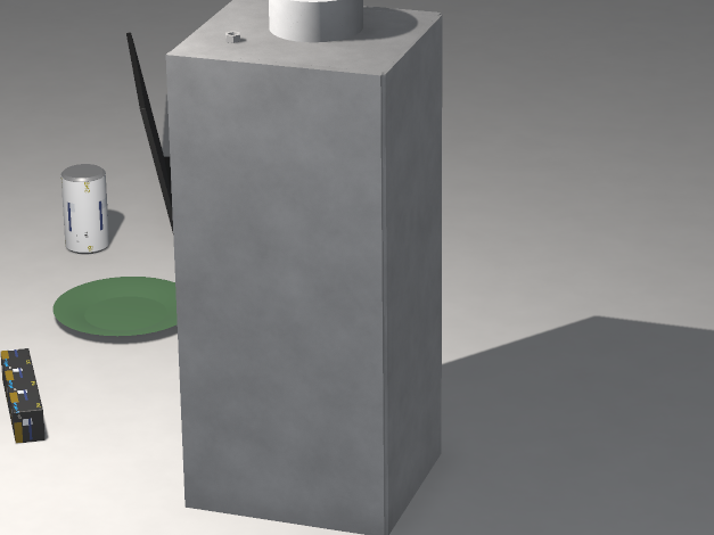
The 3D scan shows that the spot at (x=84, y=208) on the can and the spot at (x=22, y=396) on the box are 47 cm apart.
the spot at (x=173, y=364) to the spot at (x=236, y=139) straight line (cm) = 54
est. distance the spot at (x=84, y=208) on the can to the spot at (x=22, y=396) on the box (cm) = 47
